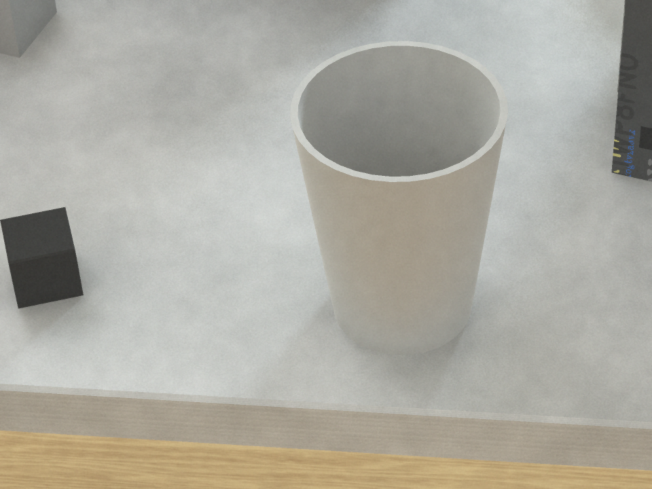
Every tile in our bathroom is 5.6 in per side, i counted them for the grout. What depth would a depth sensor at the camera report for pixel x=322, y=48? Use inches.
38 in
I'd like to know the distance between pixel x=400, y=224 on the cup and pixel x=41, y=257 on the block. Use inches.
7 in
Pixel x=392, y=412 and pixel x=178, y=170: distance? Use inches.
7 in
